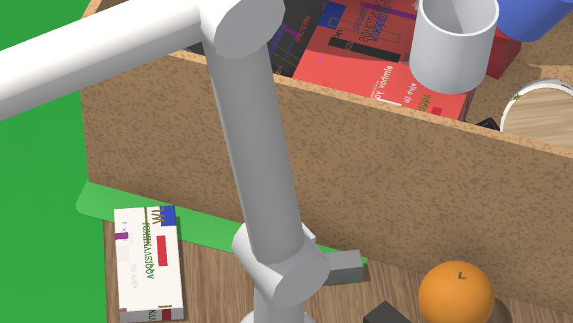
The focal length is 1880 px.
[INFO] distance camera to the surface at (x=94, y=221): 8.9 feet
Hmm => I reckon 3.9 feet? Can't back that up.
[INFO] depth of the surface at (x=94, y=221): 8.9 feet
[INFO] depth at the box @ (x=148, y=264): 5.9 feet
